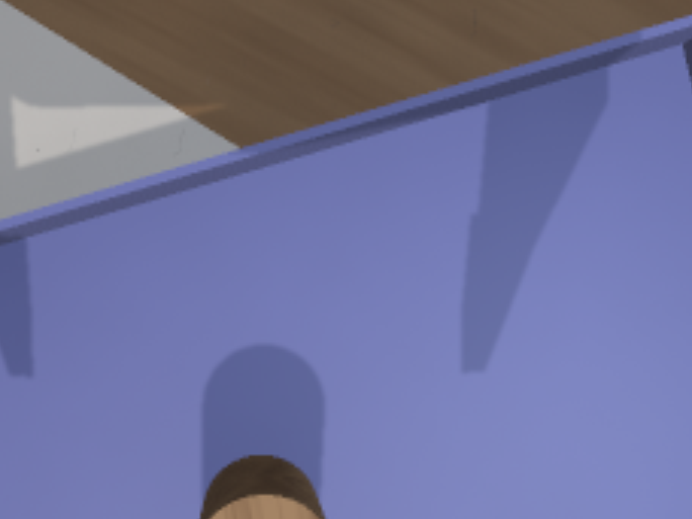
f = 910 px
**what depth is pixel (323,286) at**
238 millimeters

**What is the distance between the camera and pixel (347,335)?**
238 millimeters

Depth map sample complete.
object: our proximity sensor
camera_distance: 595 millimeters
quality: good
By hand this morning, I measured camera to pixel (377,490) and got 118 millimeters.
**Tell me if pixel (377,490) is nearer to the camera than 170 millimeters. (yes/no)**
yes

